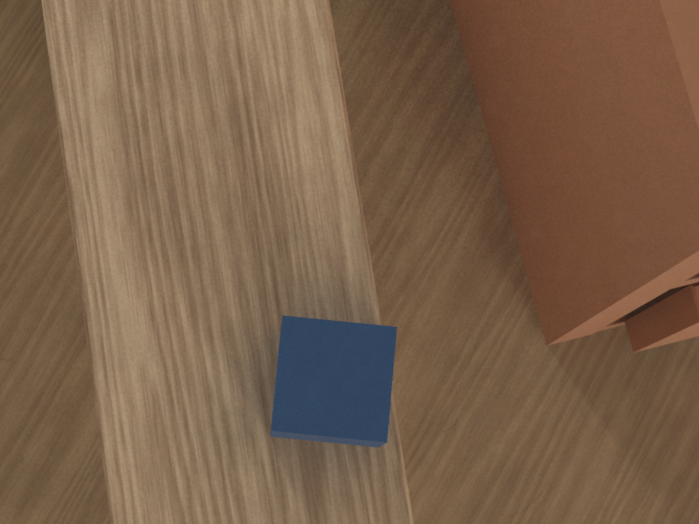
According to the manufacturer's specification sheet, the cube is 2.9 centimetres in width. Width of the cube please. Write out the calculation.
True size = 2.9 cm (from the question)
No estimate is needed, so the answer is 2.9 cm.
